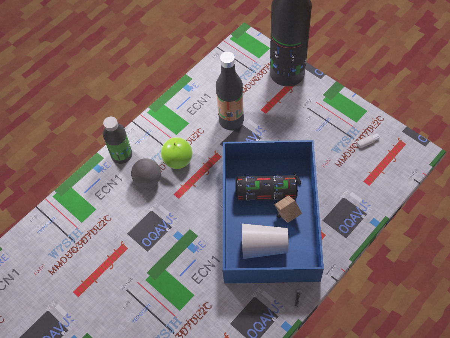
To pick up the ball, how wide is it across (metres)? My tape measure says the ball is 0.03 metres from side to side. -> 0.03 metres
